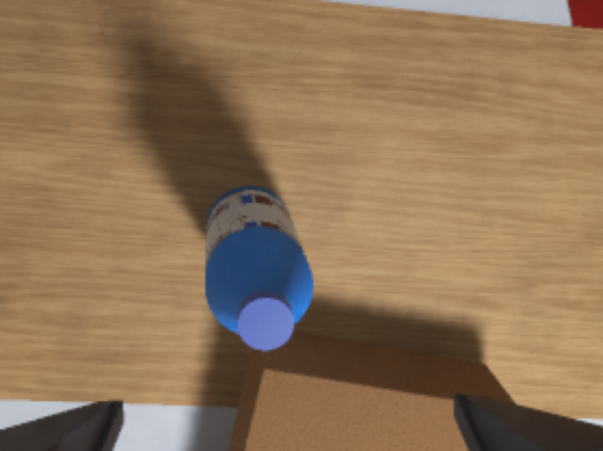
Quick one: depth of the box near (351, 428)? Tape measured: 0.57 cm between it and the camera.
About 0.57 m, going by the photo. Is 0.57 cm a typo?
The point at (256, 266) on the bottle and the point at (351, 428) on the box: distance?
0.183 m
